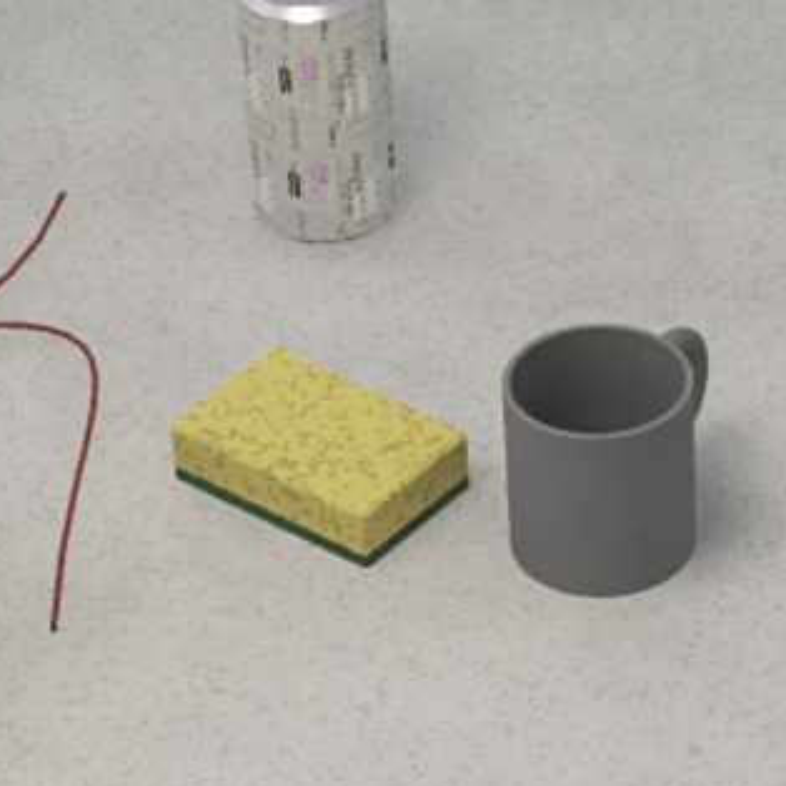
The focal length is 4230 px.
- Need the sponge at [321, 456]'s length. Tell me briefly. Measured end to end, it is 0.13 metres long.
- 0.13 metres.
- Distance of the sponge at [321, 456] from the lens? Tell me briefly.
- 2.02 metres.
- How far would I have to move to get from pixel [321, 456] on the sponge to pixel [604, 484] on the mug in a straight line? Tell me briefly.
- Straight line: 0.16 metres.
